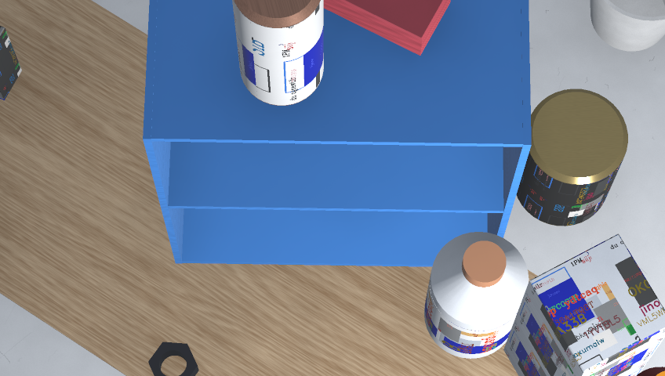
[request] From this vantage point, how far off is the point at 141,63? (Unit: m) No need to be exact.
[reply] 1.5
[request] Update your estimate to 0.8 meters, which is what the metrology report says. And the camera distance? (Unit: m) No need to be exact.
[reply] 0.8
